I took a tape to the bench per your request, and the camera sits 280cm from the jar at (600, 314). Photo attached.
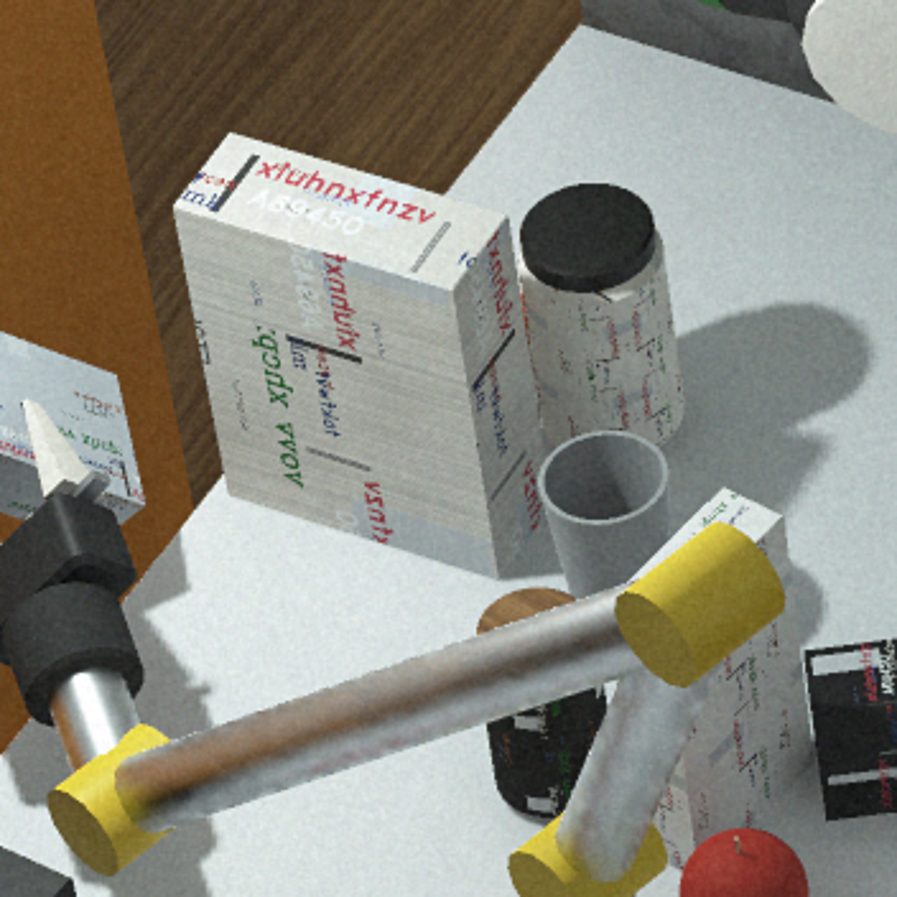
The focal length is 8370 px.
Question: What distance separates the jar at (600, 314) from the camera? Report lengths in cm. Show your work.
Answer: Distance ≈ 280.0 cm (from the question)
So the depth is 280.0 cm.
